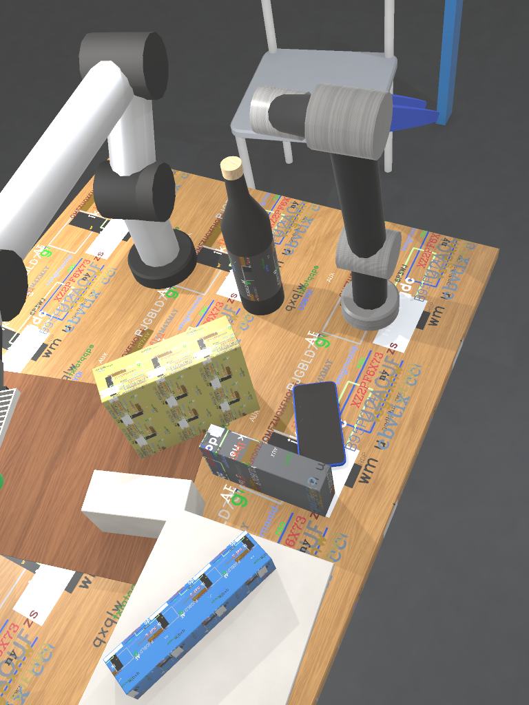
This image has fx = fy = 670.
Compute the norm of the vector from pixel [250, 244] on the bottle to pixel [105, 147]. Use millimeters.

It's about 2013 millimeters.

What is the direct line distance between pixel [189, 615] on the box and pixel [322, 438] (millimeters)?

Somewhere around 392 millimeters.

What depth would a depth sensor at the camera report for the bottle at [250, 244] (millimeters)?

The depth is 1008 millimeters.

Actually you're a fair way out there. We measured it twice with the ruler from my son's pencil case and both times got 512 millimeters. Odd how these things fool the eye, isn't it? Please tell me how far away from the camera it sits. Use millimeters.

The depth is 512 millimeters.

